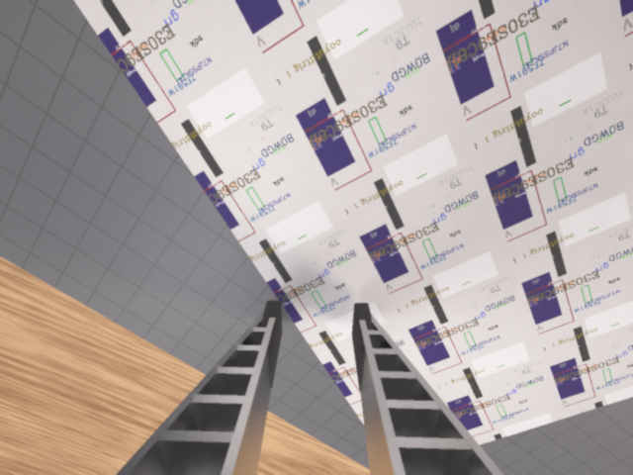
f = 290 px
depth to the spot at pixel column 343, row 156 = 12.4 centimetres.
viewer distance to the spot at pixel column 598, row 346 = 15.6 centimetres.
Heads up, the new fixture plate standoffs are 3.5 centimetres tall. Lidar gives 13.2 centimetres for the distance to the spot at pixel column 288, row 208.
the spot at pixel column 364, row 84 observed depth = 11.4 centimetres.
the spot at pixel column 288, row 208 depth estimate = 13.2 centimetres.
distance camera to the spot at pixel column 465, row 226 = 13.3 centimetres.
